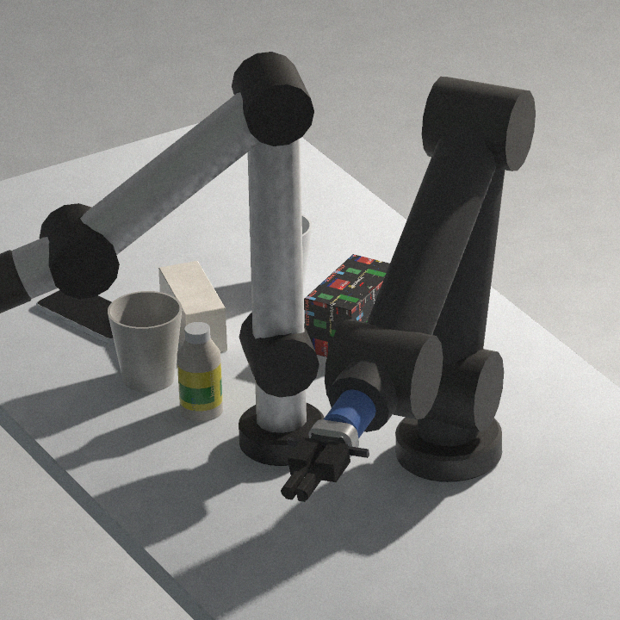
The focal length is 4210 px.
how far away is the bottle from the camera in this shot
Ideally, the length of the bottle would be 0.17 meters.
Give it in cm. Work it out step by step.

Real span ~ 12.3 cm
Opposite edges: (197, 322), (201, 421)
Span in pixels = sqrt((201 - 197)**2 + (421 - 322)**2) = 99 px
Depth = focal length * real span / span in pixels = 4210 * 12.3 / 99 = 523.1 cm
